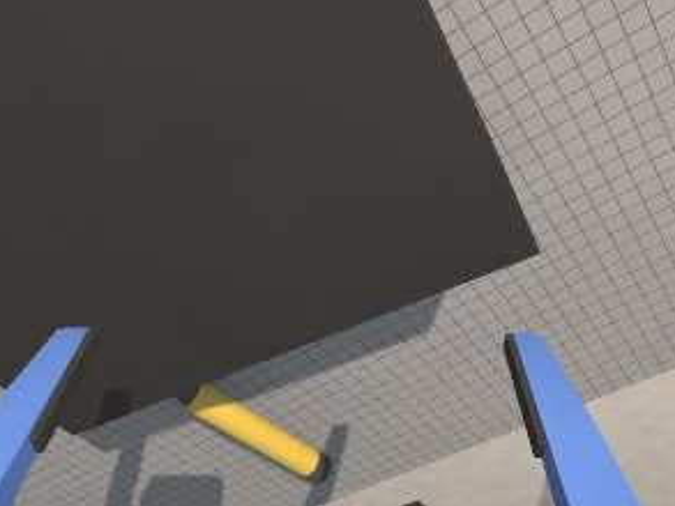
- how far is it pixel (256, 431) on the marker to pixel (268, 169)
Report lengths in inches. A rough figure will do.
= 9
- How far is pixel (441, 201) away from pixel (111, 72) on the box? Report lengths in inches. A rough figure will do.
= 4
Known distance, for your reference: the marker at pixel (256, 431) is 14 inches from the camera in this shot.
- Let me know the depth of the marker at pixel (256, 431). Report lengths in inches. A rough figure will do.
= 14
